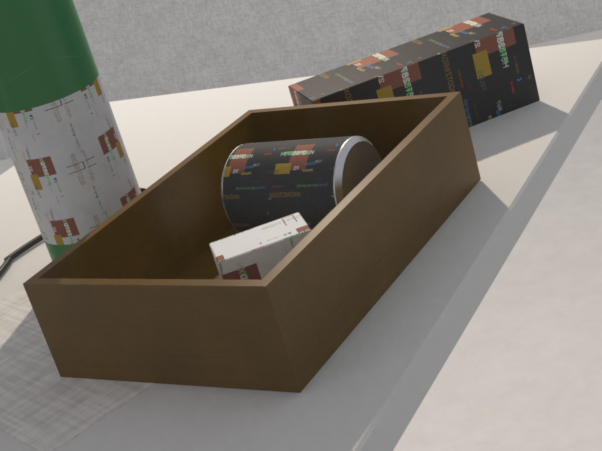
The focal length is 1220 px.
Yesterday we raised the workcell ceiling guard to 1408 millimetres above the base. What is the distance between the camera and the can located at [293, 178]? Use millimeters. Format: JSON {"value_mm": 902}
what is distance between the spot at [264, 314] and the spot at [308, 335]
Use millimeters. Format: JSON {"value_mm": 39}
